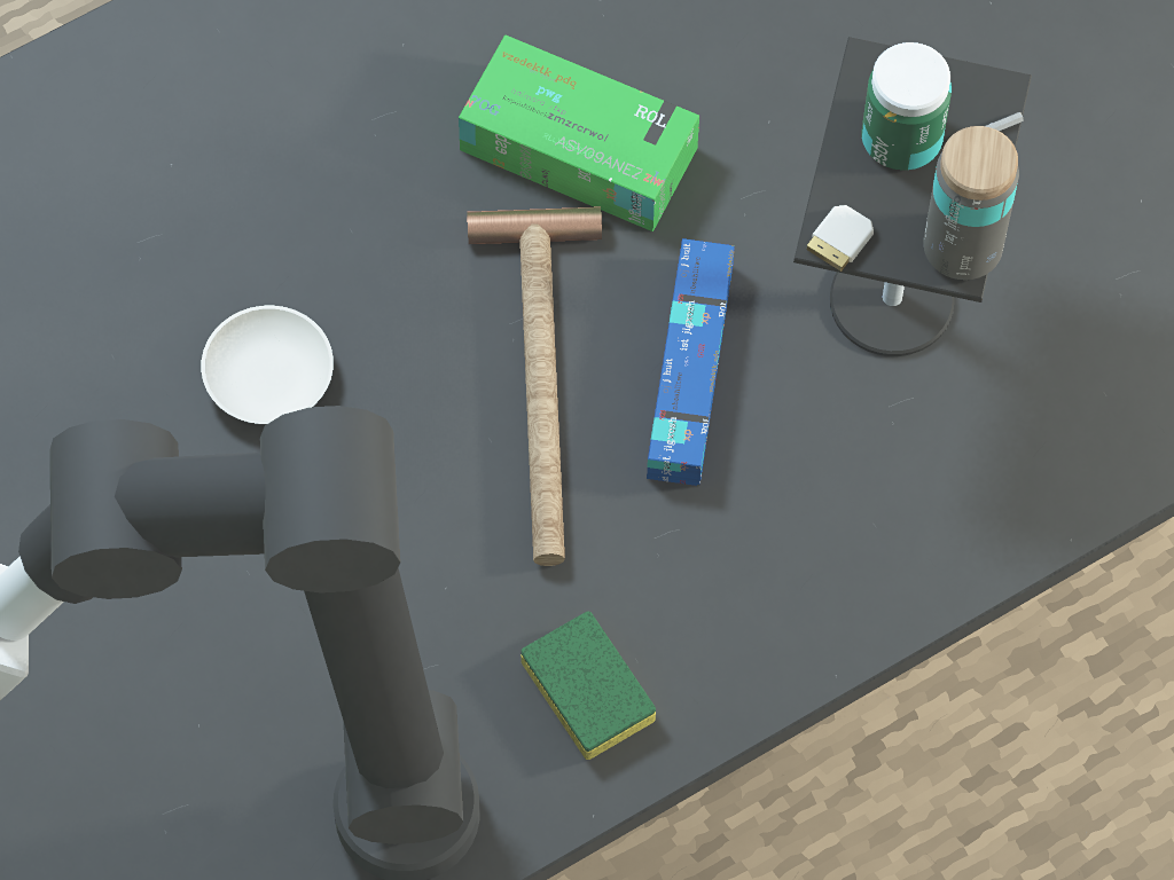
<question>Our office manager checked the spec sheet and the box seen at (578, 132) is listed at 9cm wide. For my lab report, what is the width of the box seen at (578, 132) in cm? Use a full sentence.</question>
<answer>The physical width of the box seen at (578, 132) comes out to 9 centimeters.</answer>
